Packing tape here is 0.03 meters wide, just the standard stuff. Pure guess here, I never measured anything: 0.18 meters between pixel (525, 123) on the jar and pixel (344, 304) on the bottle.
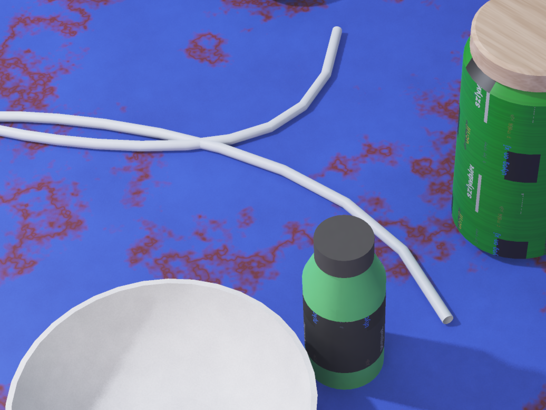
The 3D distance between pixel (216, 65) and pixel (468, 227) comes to 0.22 meters.
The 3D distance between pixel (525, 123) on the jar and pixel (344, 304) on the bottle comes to 0.13 meters.
